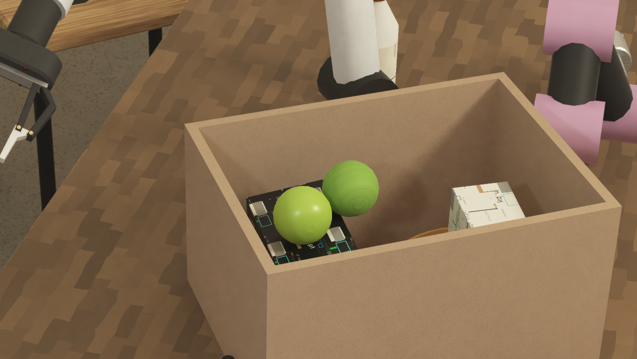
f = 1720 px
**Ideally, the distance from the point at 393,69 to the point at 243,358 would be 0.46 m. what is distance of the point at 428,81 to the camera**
Depth: 2.49 m.

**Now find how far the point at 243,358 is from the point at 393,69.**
Somewhere around 0.63 m.

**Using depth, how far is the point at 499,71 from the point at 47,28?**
Straight line: 0.77 m.

